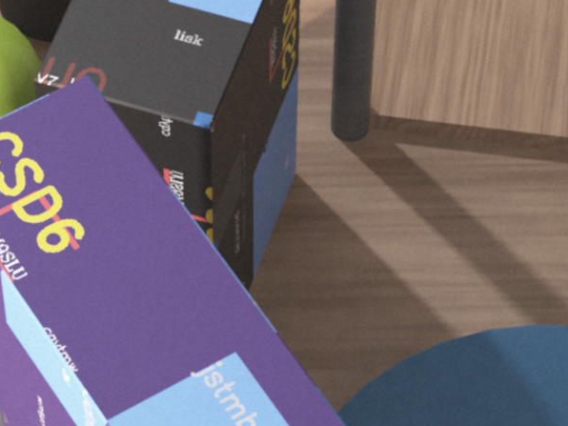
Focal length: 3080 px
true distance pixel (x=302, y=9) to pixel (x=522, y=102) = 9.8 cm.
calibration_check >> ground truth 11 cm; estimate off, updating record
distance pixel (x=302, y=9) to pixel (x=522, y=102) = 11 cm.
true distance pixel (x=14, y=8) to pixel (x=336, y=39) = 15.2 cm.
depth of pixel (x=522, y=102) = 131.2 cm.
